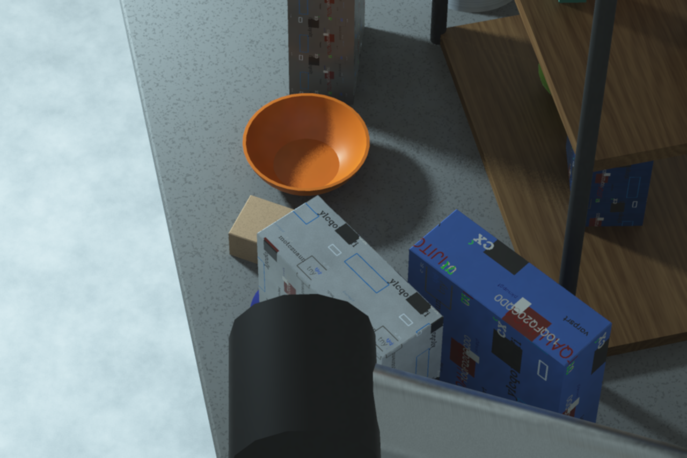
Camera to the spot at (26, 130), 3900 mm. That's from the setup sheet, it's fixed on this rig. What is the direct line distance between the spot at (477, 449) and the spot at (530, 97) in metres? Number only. 0.78
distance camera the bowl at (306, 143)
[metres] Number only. 2.77
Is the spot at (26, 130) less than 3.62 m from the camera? nope
